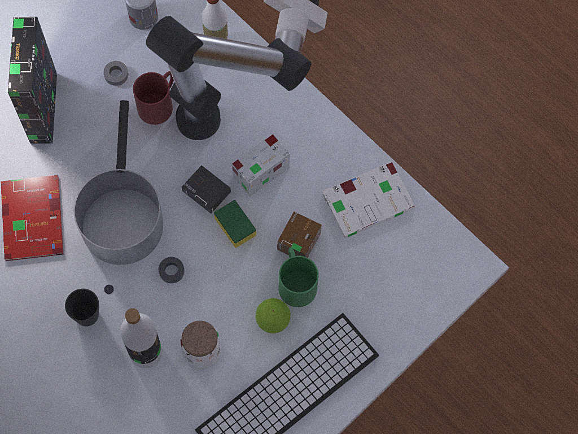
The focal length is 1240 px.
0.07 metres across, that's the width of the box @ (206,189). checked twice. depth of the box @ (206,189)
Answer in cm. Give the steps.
Physical size ≈ 7.0 cm (given)
Edge pixels: (190, 177), (221, 201)
Size in the image = √((221 - 190)² + (201 - 177)²) = 39 px
Depth = focal length × physical size / size in the image = 1240 × 7.0 / 39 = 222.6 cm
